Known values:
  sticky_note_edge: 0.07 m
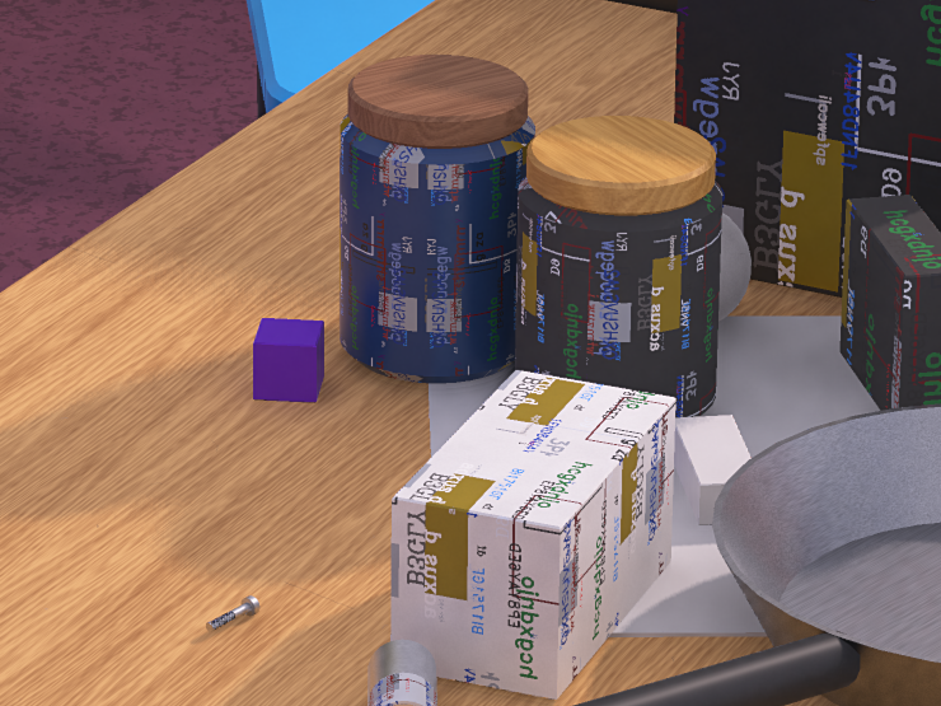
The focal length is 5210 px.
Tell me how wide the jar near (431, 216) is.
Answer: 0.08 m
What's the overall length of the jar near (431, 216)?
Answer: 0.14 m
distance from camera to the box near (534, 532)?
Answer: 1.97 m
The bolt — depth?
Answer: 2.05 m
